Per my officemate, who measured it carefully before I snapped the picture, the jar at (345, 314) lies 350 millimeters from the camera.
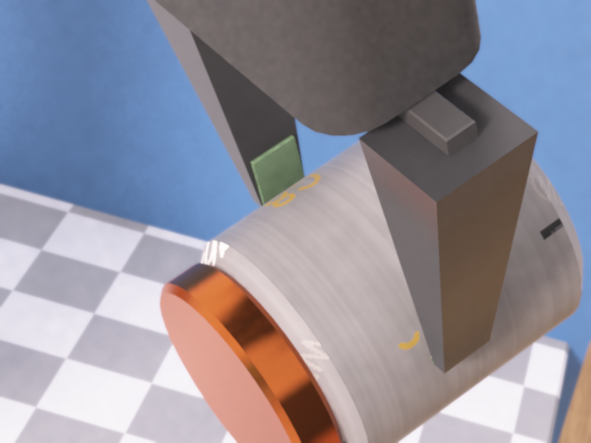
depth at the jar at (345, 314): 350 millimeters
